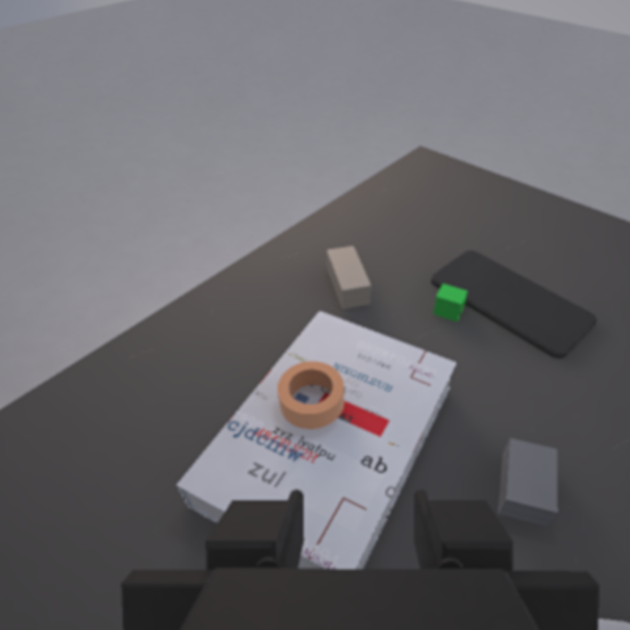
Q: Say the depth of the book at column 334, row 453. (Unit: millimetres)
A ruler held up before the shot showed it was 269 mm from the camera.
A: 269
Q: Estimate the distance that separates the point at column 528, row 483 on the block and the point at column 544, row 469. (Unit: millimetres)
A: 14
